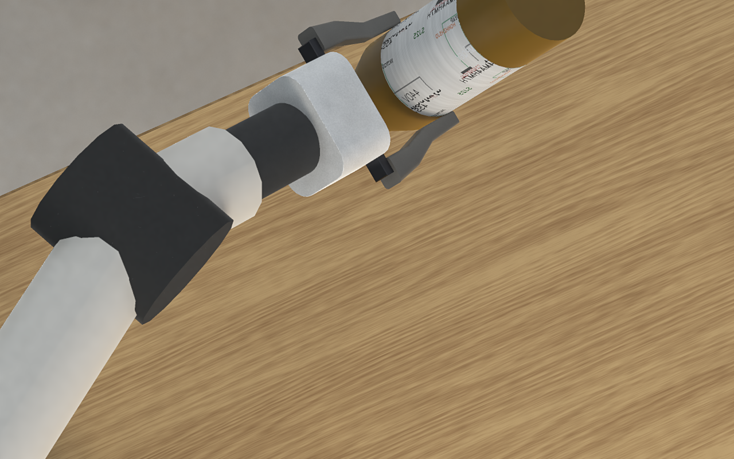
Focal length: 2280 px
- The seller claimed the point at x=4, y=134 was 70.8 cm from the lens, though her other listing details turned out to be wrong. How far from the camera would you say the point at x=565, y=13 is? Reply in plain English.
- The point at x=565, y=13 is at a depth of 126.7 cm.
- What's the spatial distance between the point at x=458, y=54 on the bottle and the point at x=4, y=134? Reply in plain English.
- Straight-line distance, the point at x=458, y=54 on the bottle to the point at x=4, y=134: 98 cm.
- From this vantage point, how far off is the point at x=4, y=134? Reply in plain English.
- The distance between the lens and the point at x=4, y=134 is 218 cm.
